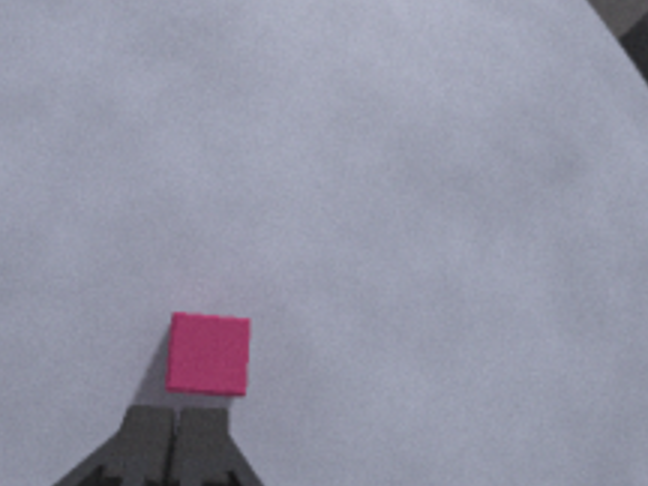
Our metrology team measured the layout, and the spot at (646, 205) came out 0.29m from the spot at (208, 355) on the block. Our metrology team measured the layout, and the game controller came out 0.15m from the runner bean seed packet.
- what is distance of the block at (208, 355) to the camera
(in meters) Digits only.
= 0.214
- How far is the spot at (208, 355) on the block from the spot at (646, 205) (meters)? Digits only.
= 0.29
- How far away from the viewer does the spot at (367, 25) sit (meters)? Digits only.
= 0.317
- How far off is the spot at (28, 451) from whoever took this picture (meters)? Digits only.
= 0.21
